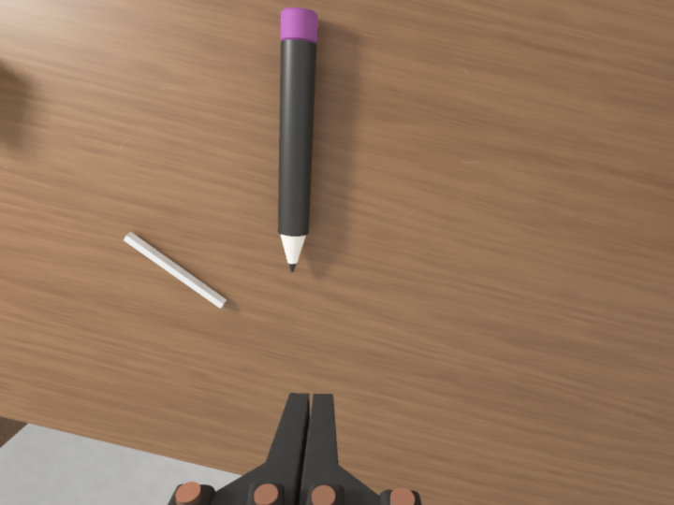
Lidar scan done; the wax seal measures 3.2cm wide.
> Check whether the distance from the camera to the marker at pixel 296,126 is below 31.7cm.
yes
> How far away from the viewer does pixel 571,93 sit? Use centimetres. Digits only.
20.6
